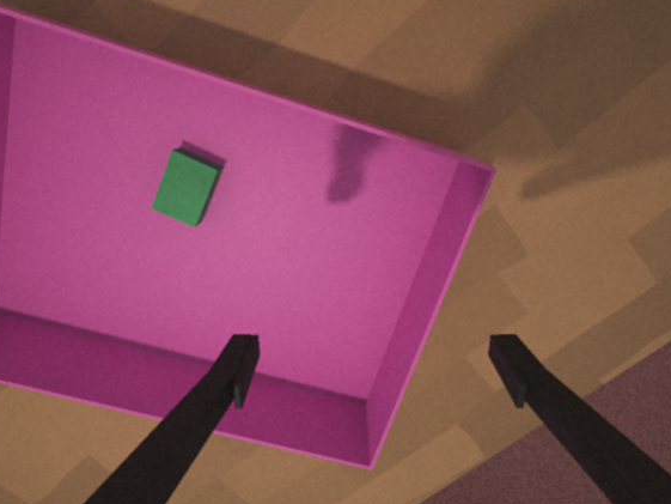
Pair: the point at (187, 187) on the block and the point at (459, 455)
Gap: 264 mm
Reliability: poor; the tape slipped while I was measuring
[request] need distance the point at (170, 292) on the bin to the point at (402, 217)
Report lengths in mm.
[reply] About 164 mm.
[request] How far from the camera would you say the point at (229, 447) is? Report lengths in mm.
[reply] About 345 mm.
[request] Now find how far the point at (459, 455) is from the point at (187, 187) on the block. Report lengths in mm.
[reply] About 287 mm.
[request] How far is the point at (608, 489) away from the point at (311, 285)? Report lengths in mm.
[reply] About 209 mm.
